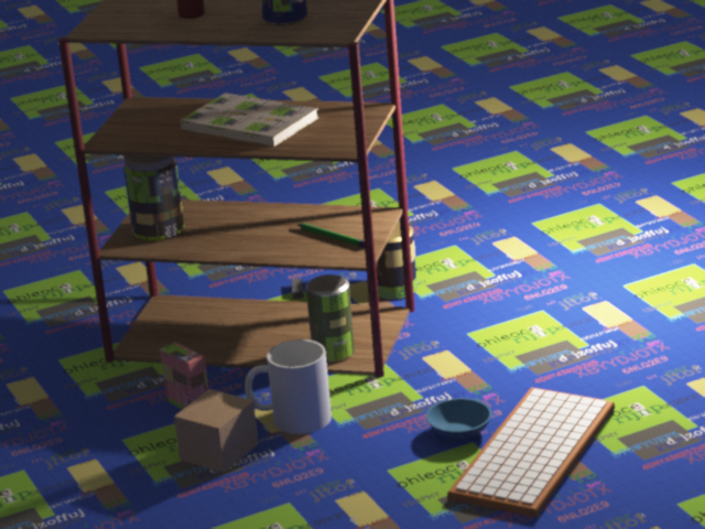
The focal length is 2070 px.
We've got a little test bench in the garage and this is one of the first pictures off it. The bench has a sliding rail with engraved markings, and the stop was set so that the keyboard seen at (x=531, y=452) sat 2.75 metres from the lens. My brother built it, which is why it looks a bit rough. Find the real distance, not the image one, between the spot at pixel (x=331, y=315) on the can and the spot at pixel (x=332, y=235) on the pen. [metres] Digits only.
0.12
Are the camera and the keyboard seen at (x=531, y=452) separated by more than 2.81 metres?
no
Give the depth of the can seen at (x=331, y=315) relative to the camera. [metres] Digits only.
3
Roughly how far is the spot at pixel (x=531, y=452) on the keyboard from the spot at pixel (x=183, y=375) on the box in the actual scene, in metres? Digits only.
0.51
